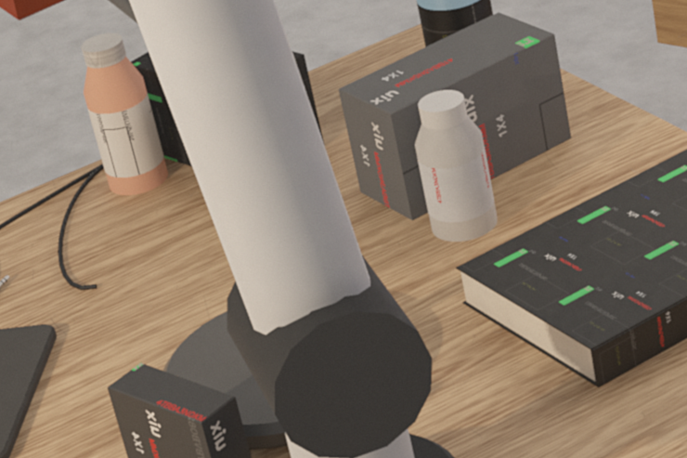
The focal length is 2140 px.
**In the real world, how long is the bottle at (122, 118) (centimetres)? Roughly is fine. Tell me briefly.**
It comes to about 12cm.

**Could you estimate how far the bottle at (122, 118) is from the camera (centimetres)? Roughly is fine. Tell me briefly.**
It's roughly 154cm from the lens.

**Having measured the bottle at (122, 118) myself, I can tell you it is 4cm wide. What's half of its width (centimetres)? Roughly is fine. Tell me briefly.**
That comes to 2cm.

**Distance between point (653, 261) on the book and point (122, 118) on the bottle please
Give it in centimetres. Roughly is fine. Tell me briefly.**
I get 40cm.

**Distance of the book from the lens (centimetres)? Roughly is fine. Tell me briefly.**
The camera is 119cm from the book.

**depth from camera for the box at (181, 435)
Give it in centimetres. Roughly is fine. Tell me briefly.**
The depth is 109cm.

